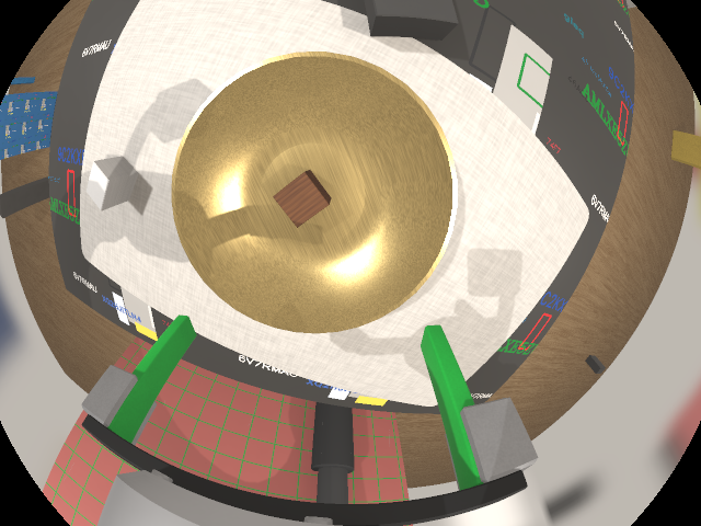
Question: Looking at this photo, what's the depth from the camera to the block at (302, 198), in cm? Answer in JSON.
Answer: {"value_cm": 13.3}

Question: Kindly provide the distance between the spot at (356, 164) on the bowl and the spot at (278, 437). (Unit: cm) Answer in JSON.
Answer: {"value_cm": 54.3}

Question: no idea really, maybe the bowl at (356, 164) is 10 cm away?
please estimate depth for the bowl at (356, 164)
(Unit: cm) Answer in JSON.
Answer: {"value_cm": 14.8}

